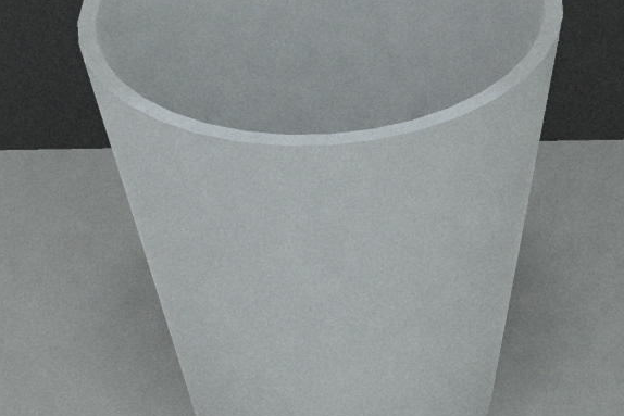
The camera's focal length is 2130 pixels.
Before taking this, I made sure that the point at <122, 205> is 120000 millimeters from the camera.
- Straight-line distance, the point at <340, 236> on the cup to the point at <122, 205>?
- 132 millimeters
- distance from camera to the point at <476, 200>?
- 354 millimeters
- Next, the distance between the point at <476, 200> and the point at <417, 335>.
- 29 millimeters
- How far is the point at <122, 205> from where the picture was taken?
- About 471 millimeters, going by the photo. Is 120000 millimeters a typo?
